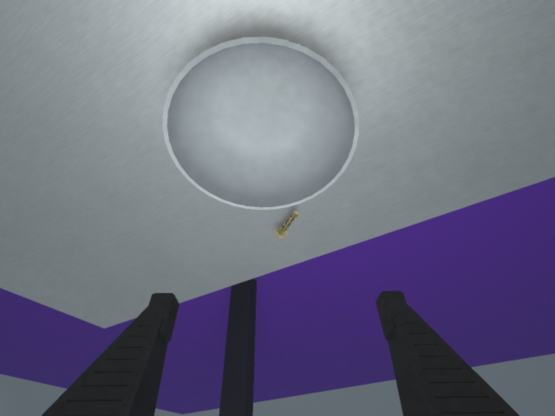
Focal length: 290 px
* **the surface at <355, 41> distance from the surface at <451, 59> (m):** 0.073
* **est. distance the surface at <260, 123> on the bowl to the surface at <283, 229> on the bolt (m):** 0.13
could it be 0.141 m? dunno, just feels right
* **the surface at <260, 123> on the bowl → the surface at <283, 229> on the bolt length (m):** 0.13
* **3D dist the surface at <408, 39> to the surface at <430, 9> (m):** 0.02
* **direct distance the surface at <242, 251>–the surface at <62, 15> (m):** 0.274
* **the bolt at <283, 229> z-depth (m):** 0.329
